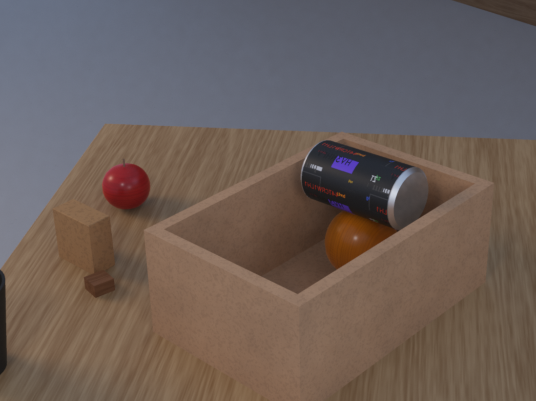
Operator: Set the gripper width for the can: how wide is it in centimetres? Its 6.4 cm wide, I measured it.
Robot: 6.4 cm
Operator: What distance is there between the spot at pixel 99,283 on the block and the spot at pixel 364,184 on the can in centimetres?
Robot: 30.3 cm
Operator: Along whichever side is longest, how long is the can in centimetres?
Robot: 13.2 cm
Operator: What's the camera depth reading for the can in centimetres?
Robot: 101.6 cm
